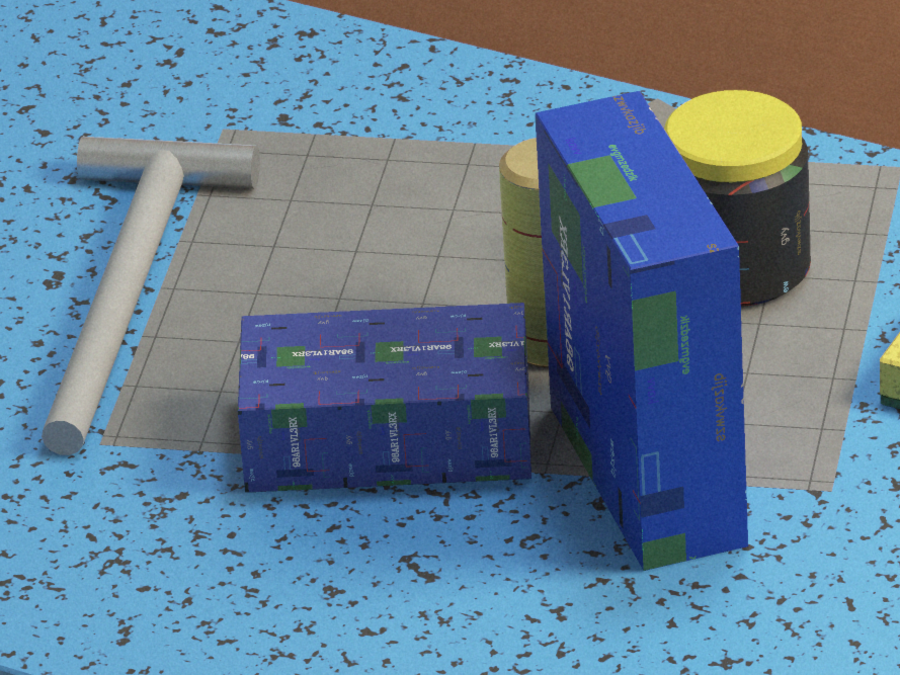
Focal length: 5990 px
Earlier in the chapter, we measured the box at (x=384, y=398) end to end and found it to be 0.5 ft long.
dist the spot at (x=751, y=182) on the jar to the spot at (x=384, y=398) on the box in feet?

0.8 ft.

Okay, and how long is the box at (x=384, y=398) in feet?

0.5 ft.

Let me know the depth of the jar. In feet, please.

10.7 ft.

